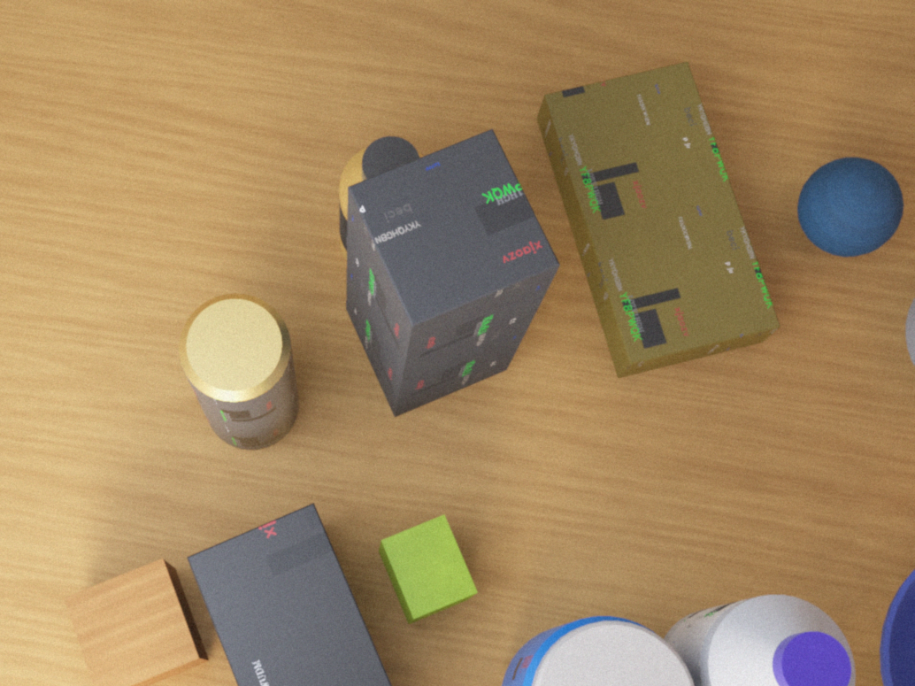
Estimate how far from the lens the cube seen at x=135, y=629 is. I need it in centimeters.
66 cm.
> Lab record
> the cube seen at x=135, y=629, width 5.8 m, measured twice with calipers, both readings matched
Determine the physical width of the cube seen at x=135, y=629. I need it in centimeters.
5.8 m can't be right. It looks like about 5.8 cm.
